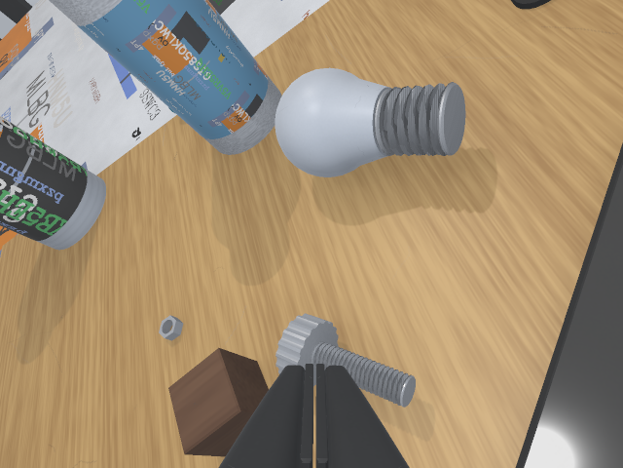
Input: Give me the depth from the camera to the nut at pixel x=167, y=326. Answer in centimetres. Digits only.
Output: 20.8
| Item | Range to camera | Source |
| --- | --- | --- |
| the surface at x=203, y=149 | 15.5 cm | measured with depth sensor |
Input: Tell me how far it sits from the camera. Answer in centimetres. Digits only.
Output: 15.5
